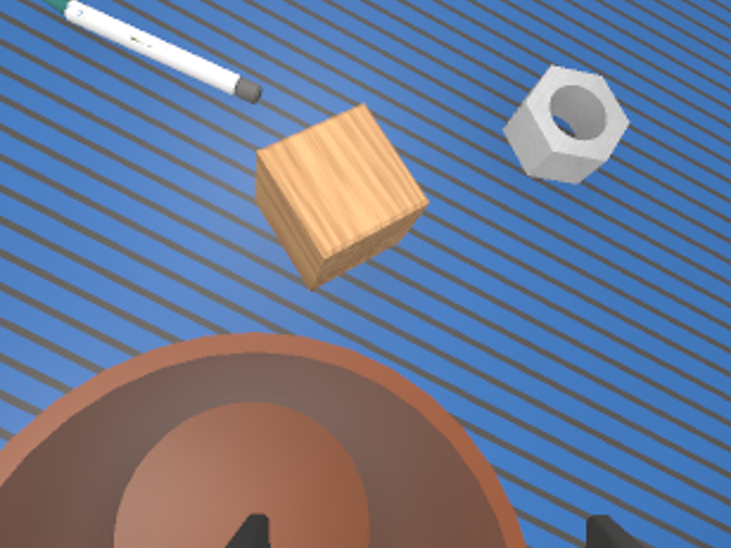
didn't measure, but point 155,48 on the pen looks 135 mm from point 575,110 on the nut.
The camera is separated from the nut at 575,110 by 236 mm.
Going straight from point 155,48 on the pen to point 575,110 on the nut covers 168 mm.
